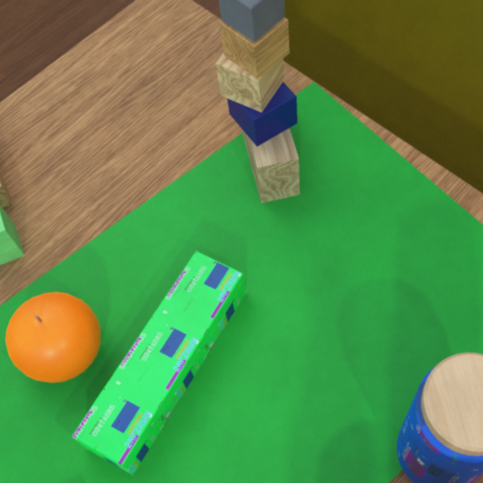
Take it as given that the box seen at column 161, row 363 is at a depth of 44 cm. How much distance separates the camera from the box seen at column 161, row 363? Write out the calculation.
Depth = 44.0 cm (as stated)
Answer: 44.0 cm
